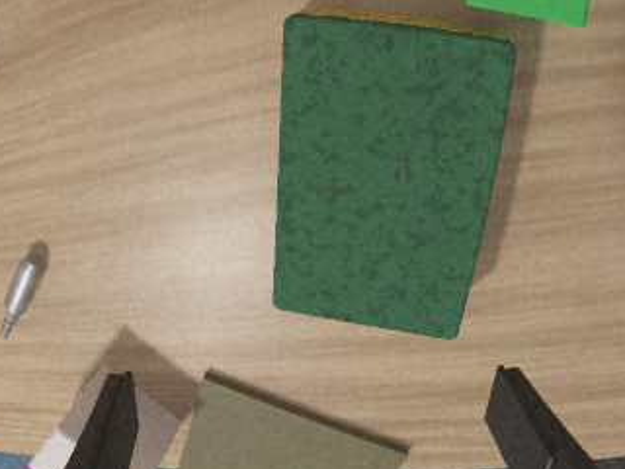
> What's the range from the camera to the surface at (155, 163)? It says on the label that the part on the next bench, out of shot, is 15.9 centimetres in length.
23.9 centimetres
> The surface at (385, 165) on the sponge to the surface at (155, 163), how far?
10.1 centimetres
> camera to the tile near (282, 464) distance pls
30.2 centimetres
